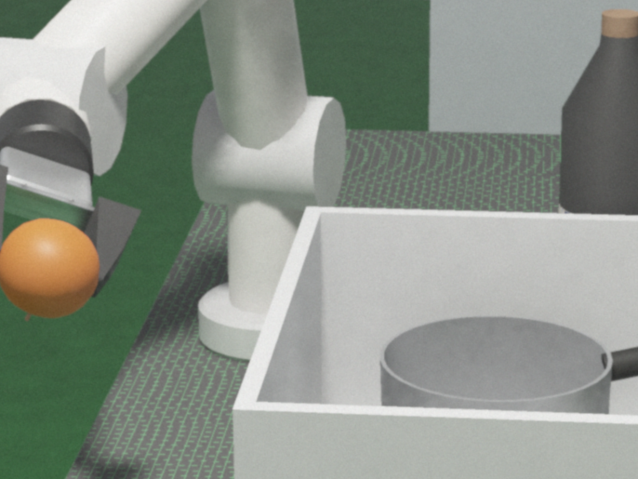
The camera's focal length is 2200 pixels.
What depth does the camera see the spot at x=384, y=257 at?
about 1.71 meters
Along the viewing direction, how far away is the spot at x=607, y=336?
about 1.71 meters
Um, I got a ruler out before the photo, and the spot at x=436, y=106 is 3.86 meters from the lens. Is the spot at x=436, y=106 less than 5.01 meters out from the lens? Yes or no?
yes
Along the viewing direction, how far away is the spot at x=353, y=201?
about 2.41 meters
